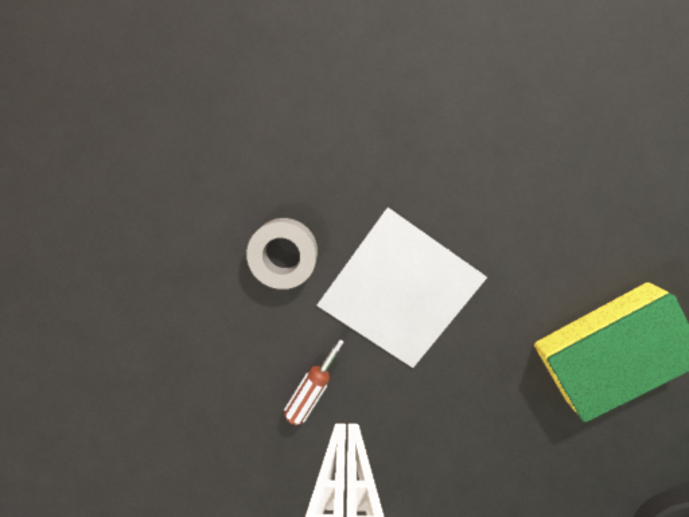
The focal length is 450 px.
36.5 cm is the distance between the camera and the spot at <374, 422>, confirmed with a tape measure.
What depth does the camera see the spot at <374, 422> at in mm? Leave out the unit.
365
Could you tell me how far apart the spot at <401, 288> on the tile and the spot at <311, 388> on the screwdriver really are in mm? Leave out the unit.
102
